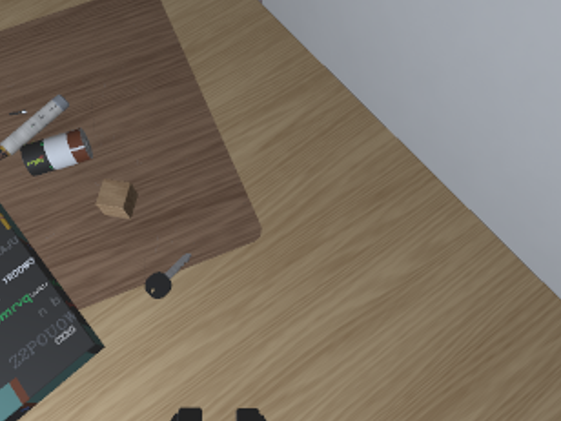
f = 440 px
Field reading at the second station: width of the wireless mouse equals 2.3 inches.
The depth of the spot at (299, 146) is 18.1 inches.
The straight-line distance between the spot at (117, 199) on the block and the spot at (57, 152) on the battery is 3.3 inches.
